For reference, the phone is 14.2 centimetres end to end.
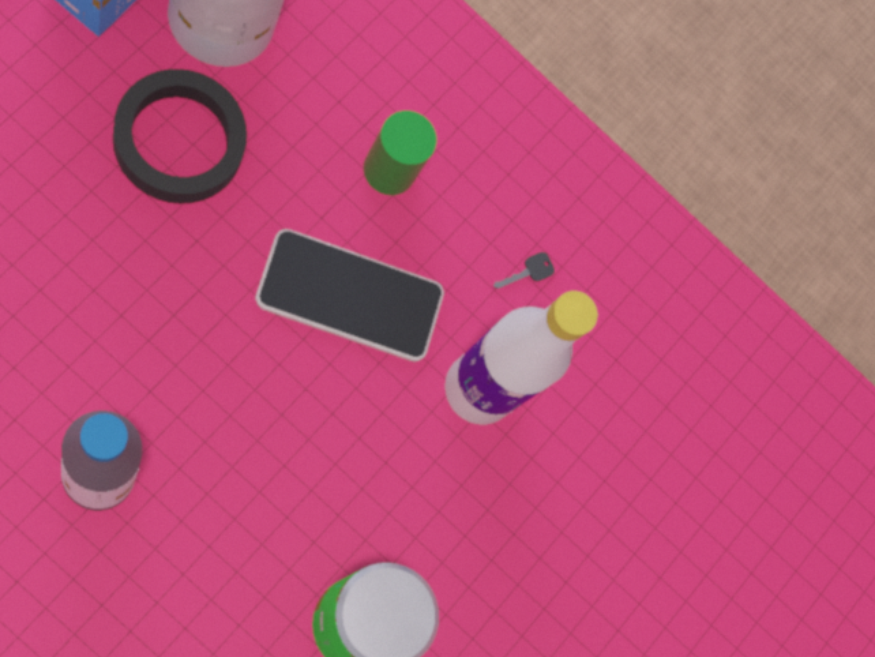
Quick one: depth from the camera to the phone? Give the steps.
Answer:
Actual span ≈ 14.2 cm (from the question)
Opposite edges: (266, 266), (434, 324)
Apparent span = √((434 - 266)² + (324 - 266)²) = 178 px
Focal length ≈ 1460 px
Depth = focal length · actual span / apparent span = 1460 · 14.2 / 178 = 116.5 cm
